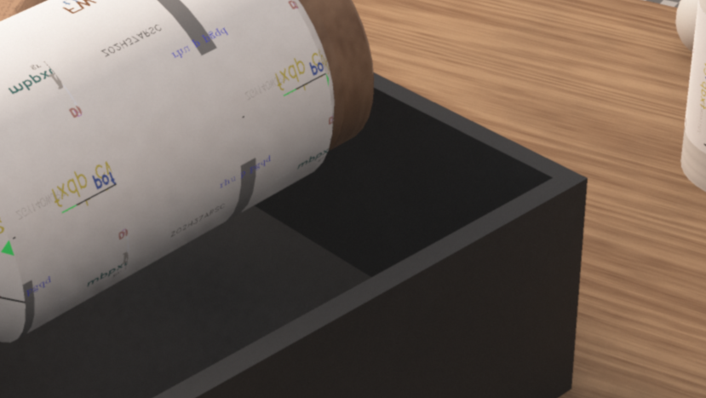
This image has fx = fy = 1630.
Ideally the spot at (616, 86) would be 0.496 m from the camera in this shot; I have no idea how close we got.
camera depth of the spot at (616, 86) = 0.655 m
